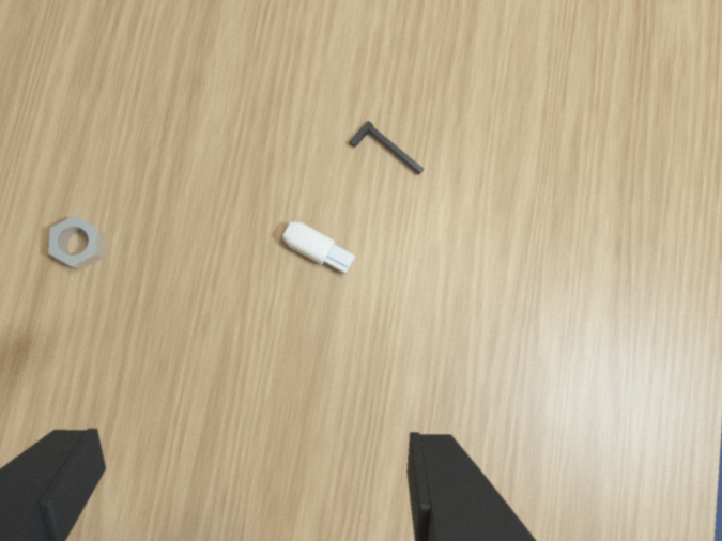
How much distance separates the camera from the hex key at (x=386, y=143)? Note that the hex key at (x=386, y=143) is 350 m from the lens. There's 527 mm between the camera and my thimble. That 350 m doesn't fit this picture. I'd estimate 350 mm.
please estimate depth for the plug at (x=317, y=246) 328 mm
